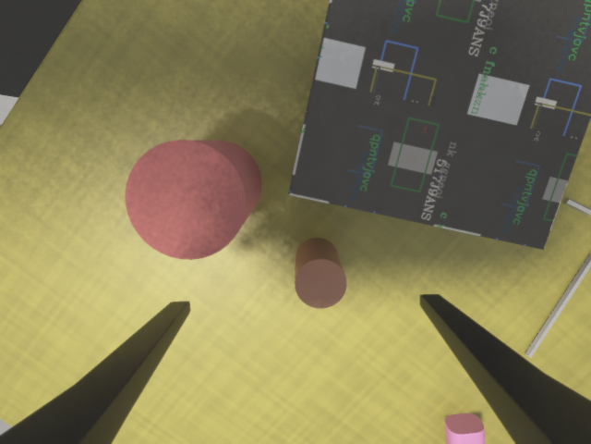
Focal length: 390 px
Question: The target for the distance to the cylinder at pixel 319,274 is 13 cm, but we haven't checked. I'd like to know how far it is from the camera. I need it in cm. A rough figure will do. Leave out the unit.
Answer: 15

